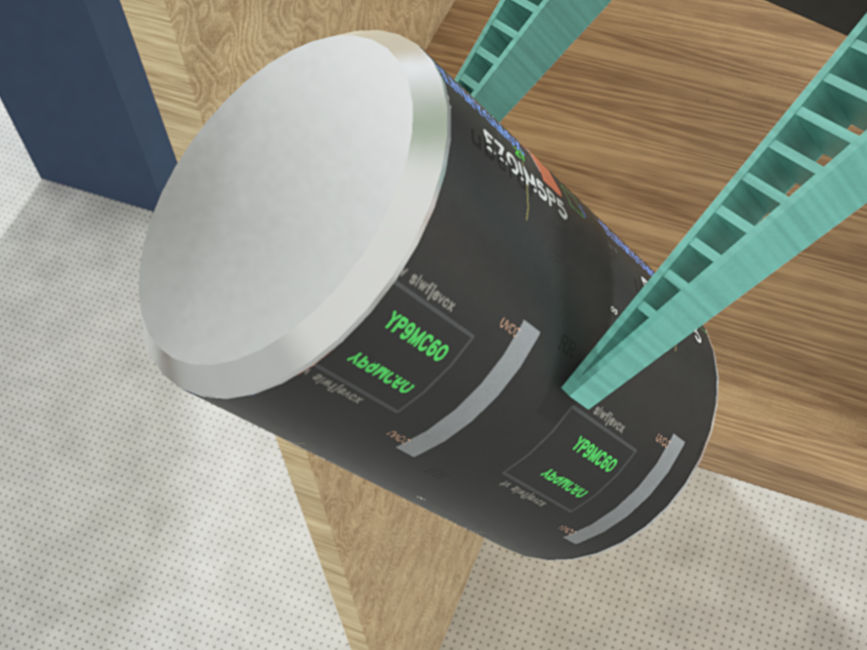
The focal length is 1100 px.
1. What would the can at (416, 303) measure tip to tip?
12.5 cm end to end.
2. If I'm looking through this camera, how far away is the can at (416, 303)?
Depth: 17.5 cm.
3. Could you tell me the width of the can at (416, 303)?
Something like 7 cm.
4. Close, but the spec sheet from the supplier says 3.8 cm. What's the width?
3.8 cm, going by the figure you gave.
